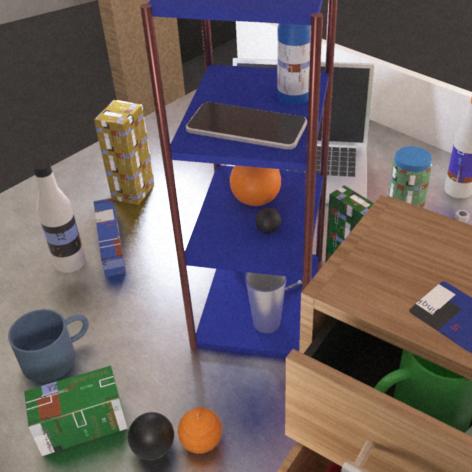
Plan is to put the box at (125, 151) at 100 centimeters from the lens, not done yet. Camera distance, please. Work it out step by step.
Real size ≈ 9.9 cm
Edge pixels: (102, 156), (149, 148)
Apparent size = sqrt((149 - 102)^2 + (156 - 148)^2) = 48 px
Focal length ≈ 650 px
Depth = focal length * real size / apparent size = 650 * 9.9 / 48 = 134.1 cm
